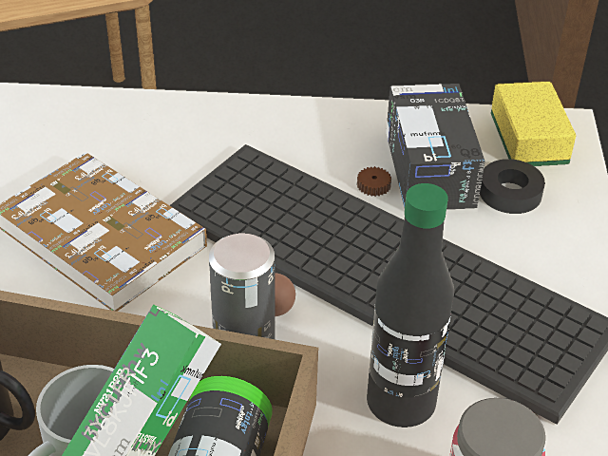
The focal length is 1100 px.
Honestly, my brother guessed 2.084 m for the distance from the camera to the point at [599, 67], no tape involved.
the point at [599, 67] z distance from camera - 2.769 m.
